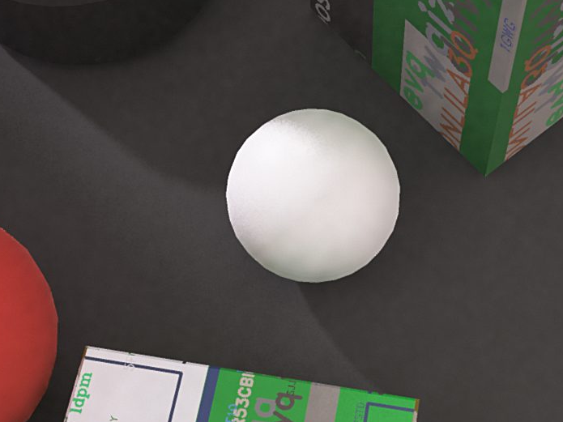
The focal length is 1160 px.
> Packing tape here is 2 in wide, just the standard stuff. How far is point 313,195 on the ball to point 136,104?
3.3 in
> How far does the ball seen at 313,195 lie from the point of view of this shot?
10.5 in
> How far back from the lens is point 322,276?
11 in
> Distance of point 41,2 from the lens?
12.1 in
